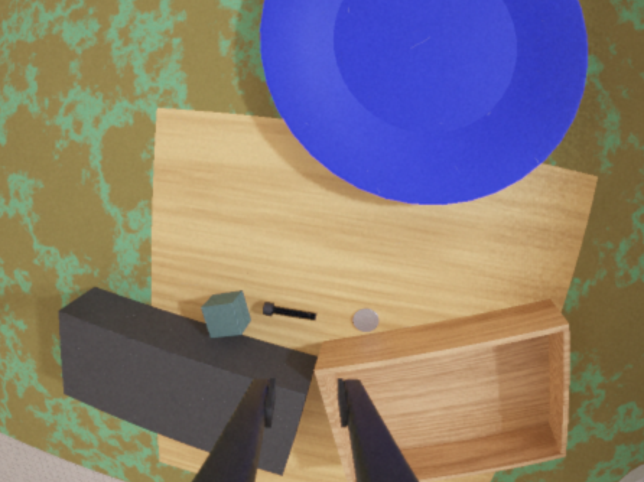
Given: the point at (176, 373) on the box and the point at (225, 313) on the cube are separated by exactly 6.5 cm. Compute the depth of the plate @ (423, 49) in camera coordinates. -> 31.6 cm
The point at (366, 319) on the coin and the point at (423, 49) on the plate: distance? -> 22.1 cm
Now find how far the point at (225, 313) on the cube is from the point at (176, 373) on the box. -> 6.5 cm
